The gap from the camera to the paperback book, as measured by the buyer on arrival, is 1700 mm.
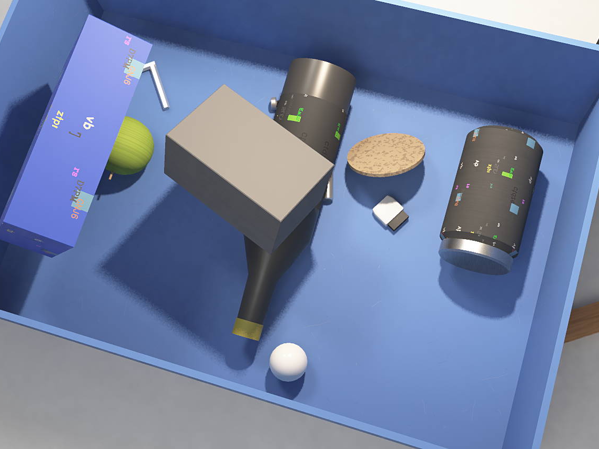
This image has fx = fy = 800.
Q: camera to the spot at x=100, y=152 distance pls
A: Along the camera's viewing axis, the spot at x=100, y=152 is 726 mm out.
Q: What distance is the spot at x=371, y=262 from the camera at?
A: The spot at x=371, y=262 sits 878 mm from the camera.
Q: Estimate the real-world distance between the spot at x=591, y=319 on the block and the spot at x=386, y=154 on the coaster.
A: The 3D distance between the spot at x=591, y=319 on the block and the spot at x=386, y=154 on the coaster comes to 278 mm.
